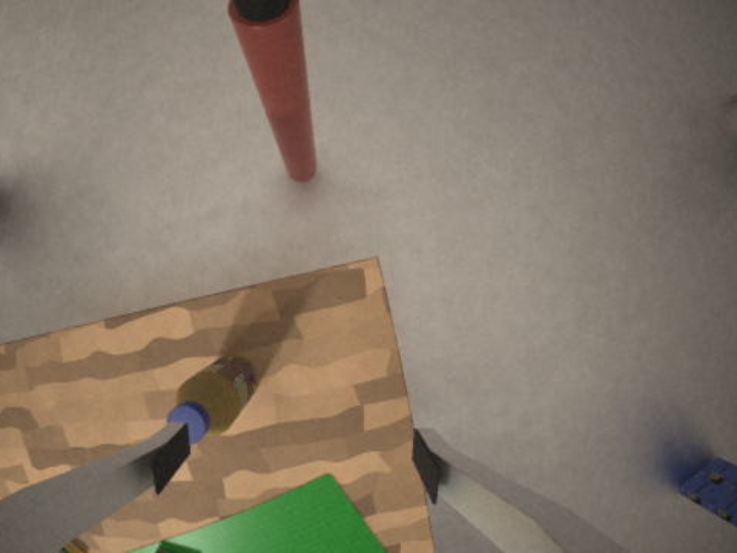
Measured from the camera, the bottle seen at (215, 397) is 0.277 meters away.
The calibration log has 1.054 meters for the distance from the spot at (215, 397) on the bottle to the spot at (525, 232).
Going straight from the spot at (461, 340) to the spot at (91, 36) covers 1.639 meters.
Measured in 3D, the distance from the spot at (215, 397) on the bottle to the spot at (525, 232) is 1.054 meters.
